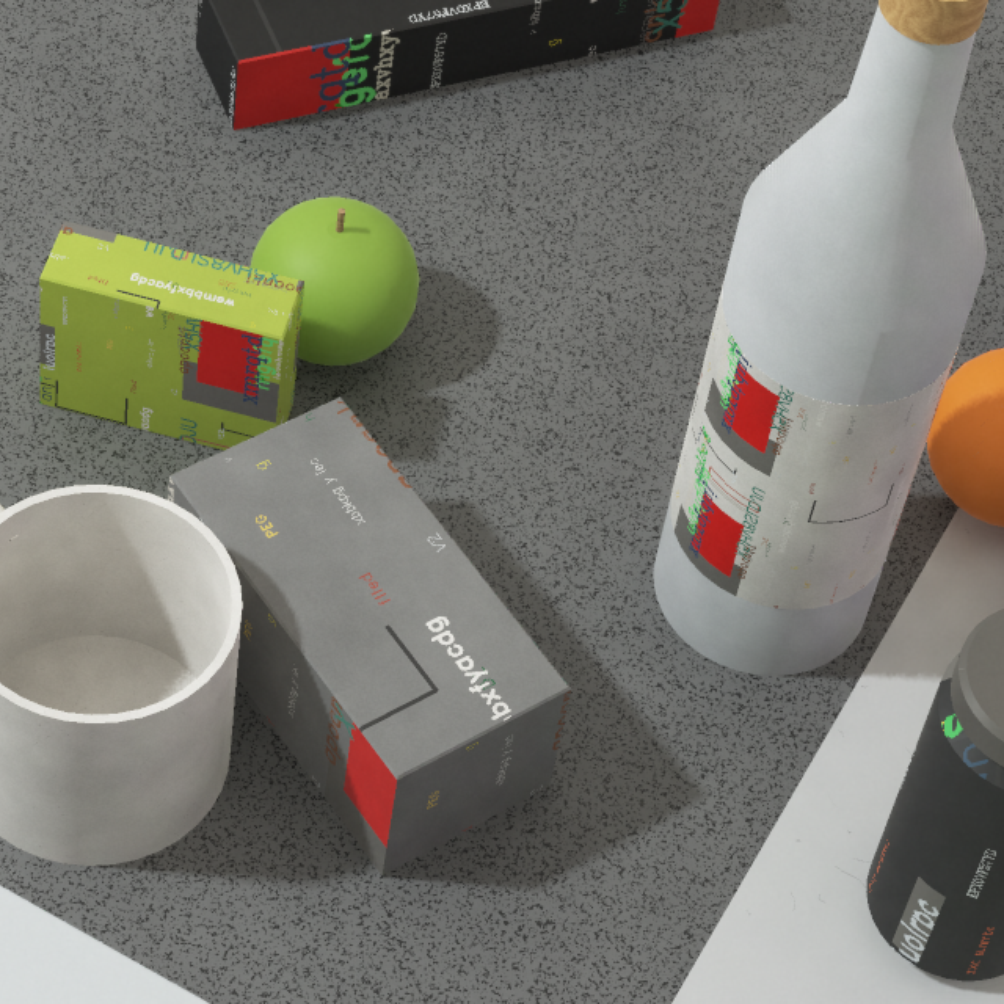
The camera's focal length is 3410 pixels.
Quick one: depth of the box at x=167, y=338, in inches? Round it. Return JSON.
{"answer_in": 45}
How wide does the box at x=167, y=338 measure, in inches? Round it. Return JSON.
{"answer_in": 3}
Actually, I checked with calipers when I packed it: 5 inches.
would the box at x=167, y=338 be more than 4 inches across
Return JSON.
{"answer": true}
